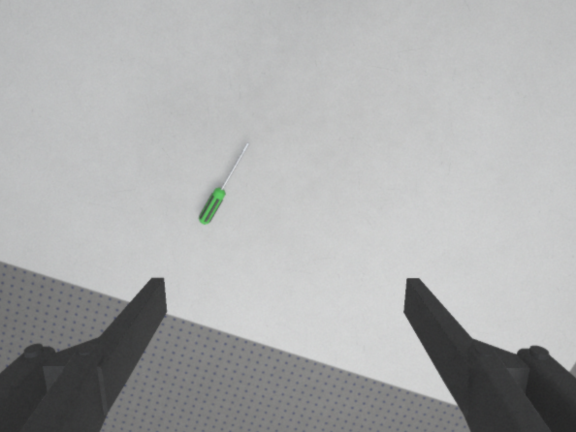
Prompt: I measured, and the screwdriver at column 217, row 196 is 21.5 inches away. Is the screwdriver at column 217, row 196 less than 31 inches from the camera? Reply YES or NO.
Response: YES.

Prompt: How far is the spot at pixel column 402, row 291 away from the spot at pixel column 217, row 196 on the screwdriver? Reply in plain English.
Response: Straight line: 12.7 inches.

